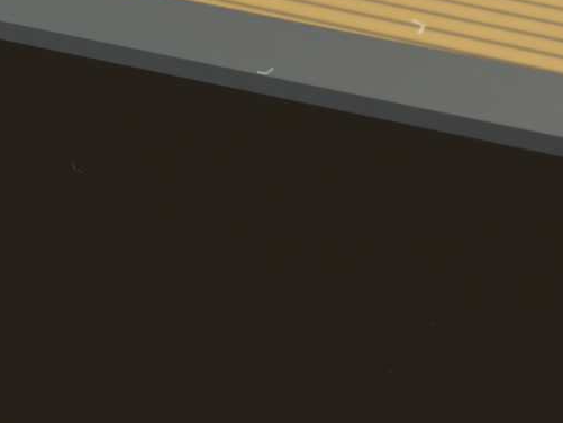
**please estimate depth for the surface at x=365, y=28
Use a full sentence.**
The camera is separated from the surface at x=365, y=28 by 510 millimetres.

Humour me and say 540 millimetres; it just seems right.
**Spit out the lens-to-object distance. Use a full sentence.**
The range from the camera to the surface at x=365, y=28 is 510 millimetres.

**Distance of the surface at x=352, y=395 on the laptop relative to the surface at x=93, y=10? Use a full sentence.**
Going straight from the surface at x=352, y=395 on the laptop to the surface at x=93, y=10 covers 47 millimetres.

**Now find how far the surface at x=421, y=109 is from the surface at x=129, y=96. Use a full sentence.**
Going straight from the surface at x=129, y=96 to the surface at x=421, y=109 covers 25 millimetres.

